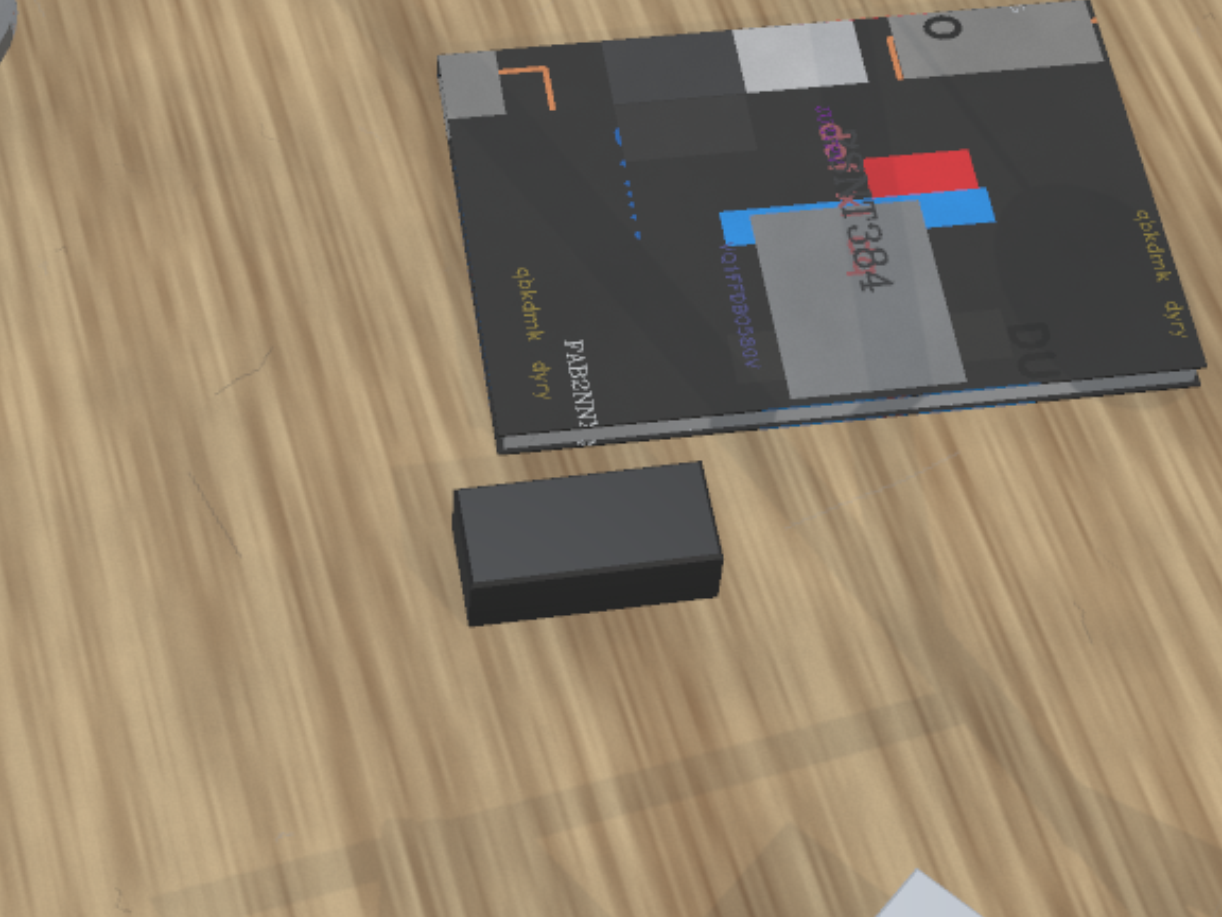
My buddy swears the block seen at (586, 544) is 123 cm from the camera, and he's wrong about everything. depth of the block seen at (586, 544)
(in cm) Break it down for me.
Real size ≈ 3.6 cm
Edges: (579, 476), (595, 609)
Size in the image = √((595 − 579)² + (609 − 476)²) = 134 px
Focal length ≈ 3280 px
Distance = focal length × real size / size in the image = 3280 × 3.6 / 134 = 88.1 cm
